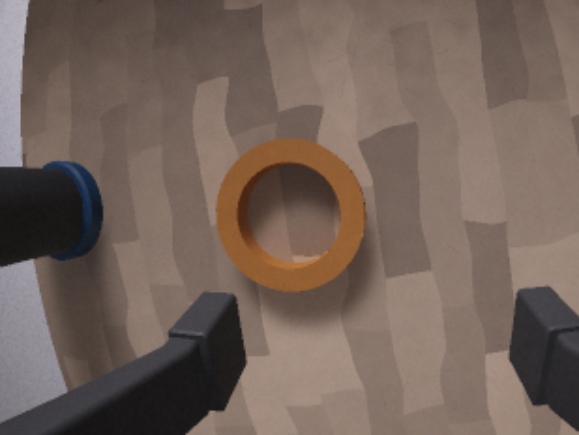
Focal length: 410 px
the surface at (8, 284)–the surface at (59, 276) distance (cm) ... 125.3
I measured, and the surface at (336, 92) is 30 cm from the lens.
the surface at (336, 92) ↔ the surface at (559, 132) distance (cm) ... 17.9
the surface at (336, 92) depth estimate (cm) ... 30
